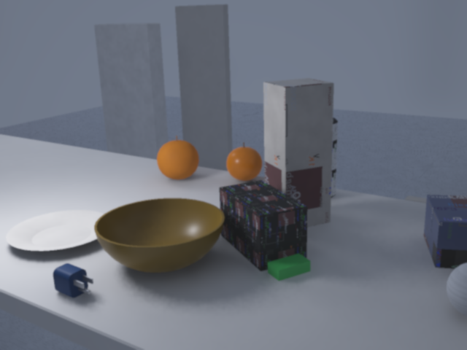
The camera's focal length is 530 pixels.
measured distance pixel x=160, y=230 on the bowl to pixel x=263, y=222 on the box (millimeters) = 178
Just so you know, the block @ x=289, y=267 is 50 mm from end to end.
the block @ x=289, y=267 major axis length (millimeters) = 50
